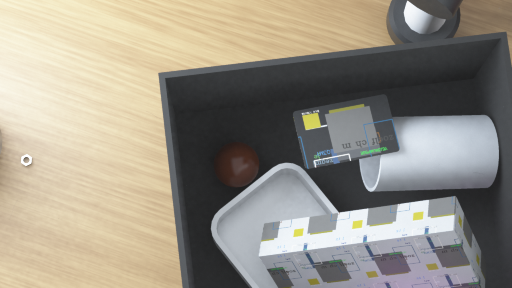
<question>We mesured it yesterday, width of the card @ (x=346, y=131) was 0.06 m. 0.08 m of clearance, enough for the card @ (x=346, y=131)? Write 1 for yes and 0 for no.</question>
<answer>1</answer>
